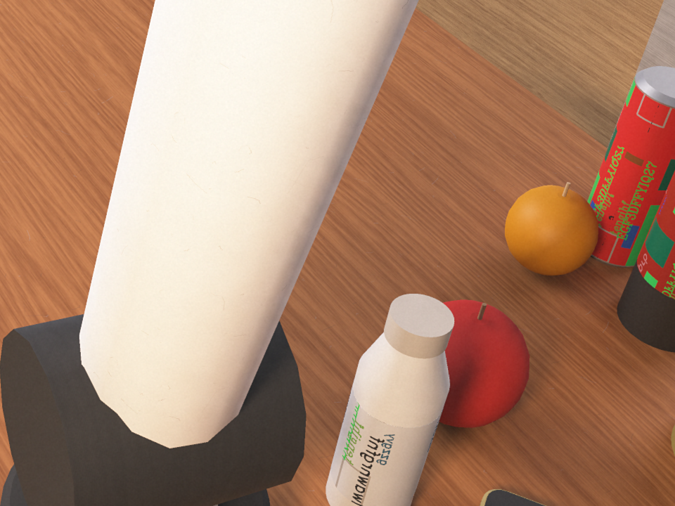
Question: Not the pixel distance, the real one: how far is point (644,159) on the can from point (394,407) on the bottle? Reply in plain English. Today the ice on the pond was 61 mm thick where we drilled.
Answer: My estimate is 310 mm.

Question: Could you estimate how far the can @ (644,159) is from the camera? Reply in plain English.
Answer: Estimated at 752 mm.

